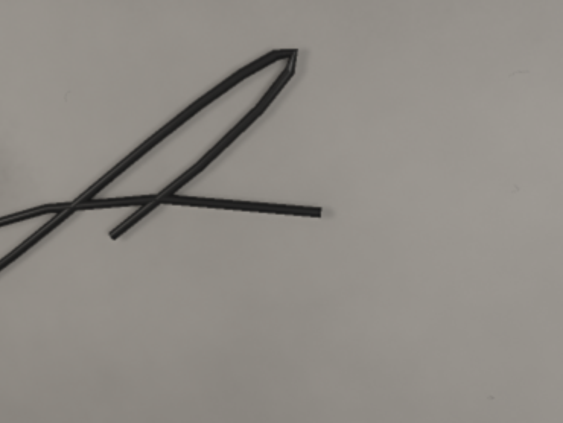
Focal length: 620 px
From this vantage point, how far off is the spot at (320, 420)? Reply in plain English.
I'd estimate 0.294 metres.

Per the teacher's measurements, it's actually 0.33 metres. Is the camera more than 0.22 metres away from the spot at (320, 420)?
Yes.

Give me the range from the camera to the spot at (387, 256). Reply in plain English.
Depth: 0.304 metres.

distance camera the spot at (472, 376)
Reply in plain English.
That's 0.314 metres.

